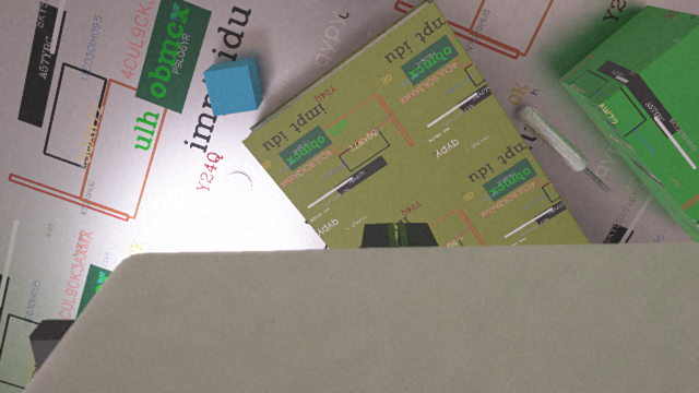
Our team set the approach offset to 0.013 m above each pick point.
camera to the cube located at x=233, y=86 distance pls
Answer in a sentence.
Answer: Measured from the camera, the cube located at x=233, y=86 is 0.429 m away.
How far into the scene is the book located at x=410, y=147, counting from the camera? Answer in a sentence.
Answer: The book located at x=410, y=147 is at a depth of 0.44 m.
